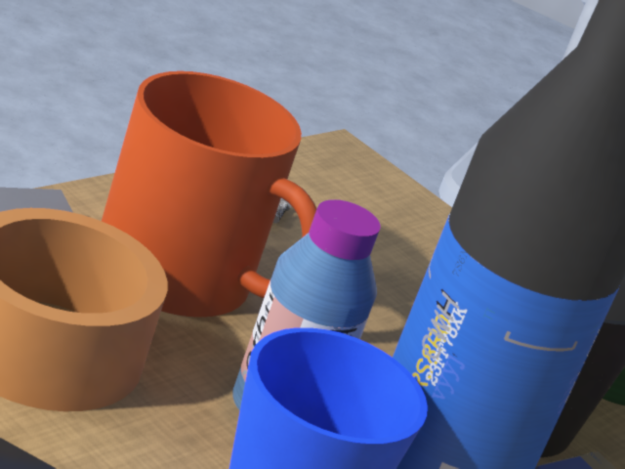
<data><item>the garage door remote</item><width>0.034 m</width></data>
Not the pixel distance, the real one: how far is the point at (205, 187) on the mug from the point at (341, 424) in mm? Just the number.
154

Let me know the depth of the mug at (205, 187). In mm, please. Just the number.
812

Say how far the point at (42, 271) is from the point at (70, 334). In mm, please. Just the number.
88

